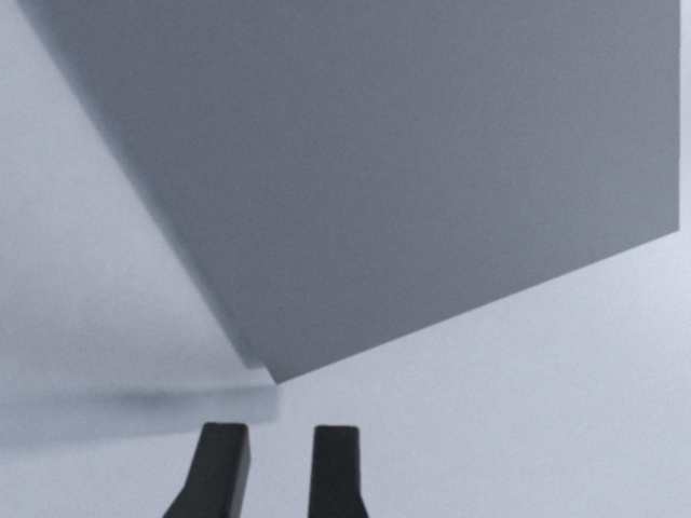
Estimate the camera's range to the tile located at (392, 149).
78 mm
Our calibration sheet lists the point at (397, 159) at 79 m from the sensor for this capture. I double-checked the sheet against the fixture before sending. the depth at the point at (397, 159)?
I think there's been a mix-up: it looks like 79 mm, not 79 m.
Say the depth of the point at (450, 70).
74 mm
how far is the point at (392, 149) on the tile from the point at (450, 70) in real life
13 mm
